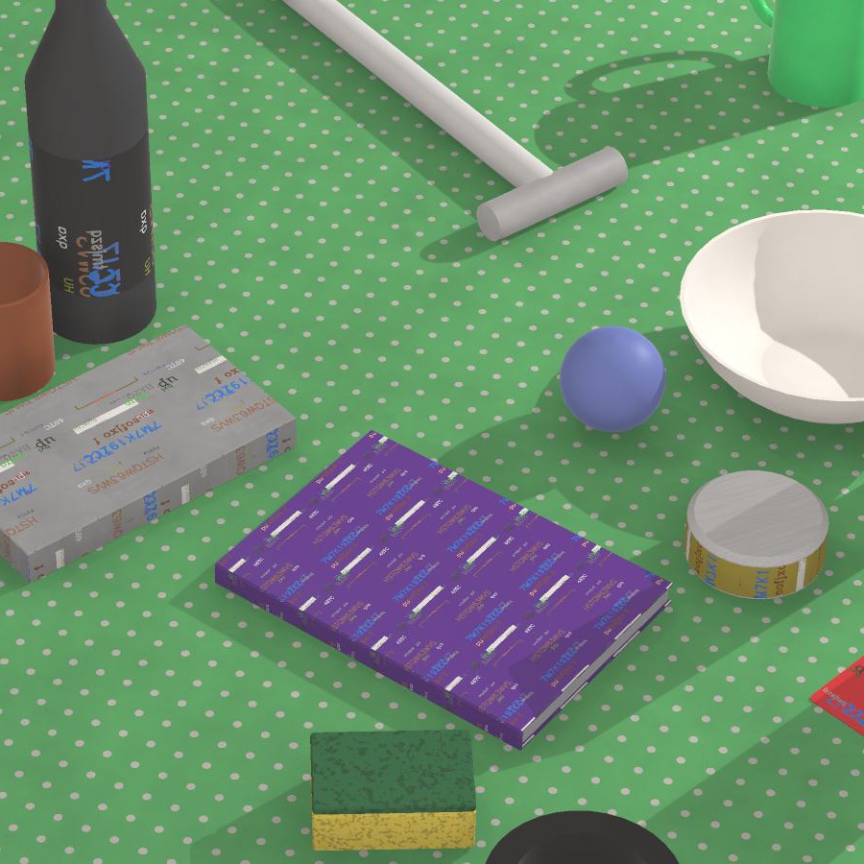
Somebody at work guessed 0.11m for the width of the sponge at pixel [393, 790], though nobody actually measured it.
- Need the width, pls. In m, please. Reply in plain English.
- Somewhere near 0.09m.
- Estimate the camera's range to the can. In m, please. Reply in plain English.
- Its depth is about 2.1m.
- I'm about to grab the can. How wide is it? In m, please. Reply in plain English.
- roughly 0.08m
